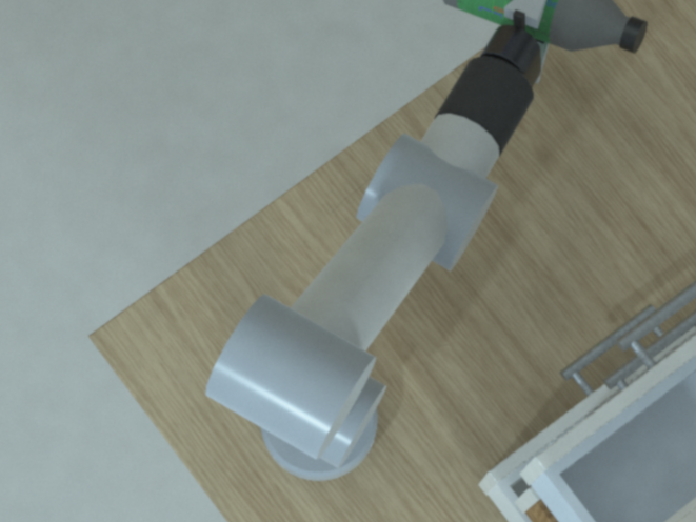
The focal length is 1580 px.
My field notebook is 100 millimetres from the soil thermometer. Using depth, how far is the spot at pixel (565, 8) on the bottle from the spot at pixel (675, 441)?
roughly 383 millimetres
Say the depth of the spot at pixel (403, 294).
Looks like 1196 millimetres.
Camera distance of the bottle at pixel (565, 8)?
Depth: 1352 millimetres.
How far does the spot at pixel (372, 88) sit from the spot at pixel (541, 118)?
About 840 millimetres.
